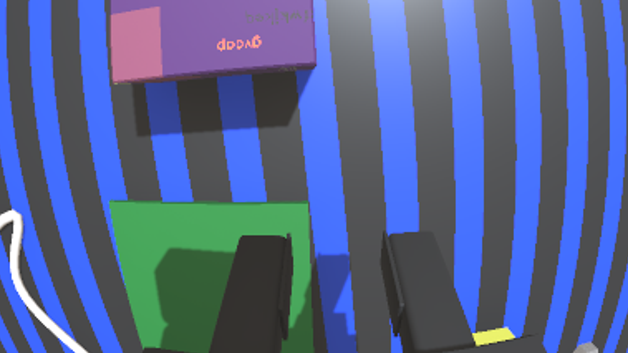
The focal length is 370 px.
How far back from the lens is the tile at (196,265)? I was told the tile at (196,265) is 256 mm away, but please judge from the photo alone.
166 mm
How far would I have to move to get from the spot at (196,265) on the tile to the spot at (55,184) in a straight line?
84 mm
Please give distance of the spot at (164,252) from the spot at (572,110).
212 mm
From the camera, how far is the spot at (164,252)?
164 mm
